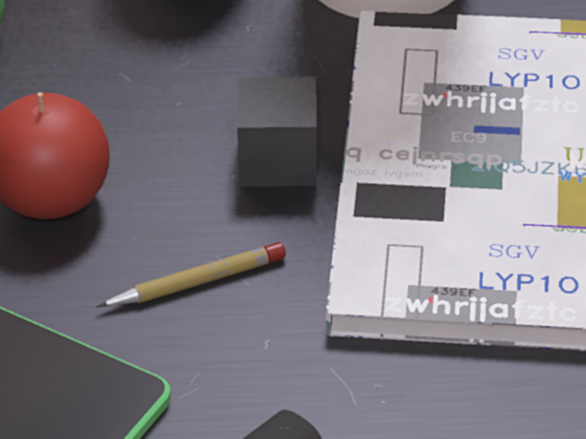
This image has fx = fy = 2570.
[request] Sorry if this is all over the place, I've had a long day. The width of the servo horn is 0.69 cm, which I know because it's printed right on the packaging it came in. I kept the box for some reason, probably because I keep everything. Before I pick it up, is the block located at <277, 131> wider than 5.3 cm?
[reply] no
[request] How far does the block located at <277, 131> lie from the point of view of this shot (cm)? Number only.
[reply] 122
